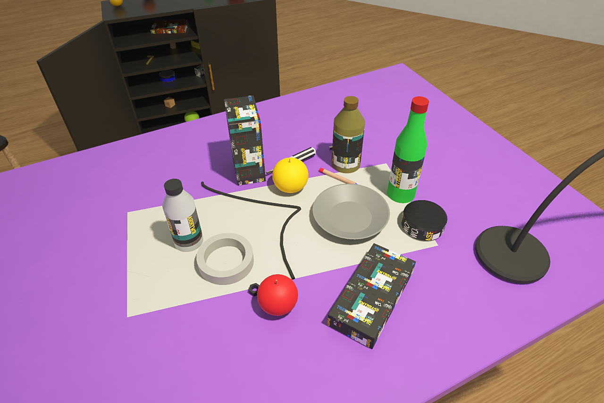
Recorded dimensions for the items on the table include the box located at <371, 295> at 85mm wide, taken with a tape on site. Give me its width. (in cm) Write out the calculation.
Actual size ~ 8.5 cm, as given
Answer: 8.5 cm
